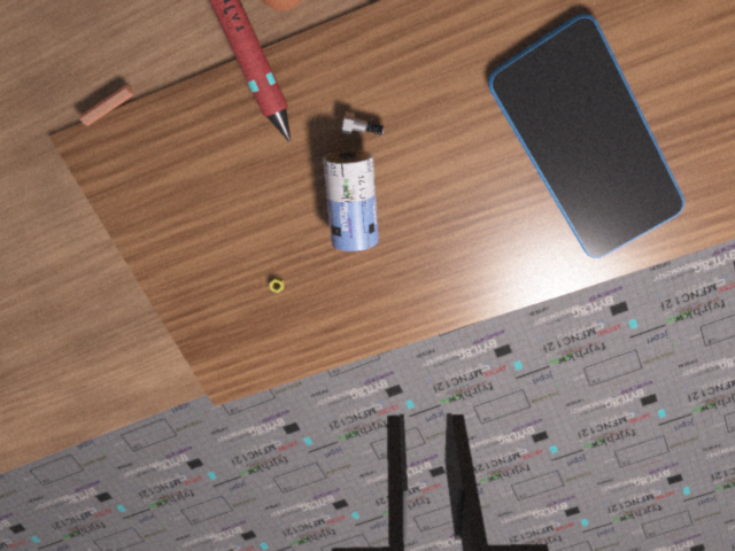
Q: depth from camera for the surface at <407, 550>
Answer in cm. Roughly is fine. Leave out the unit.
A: 161
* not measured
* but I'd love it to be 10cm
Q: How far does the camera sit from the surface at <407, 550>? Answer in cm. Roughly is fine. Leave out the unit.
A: 161
